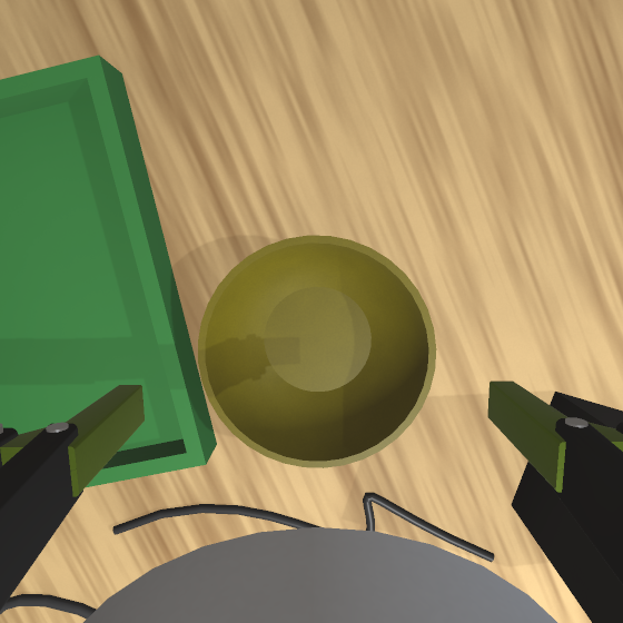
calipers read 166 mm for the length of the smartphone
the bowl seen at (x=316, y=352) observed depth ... 224 mm
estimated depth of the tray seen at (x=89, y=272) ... 223 mm
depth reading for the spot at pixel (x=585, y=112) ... 209 mm
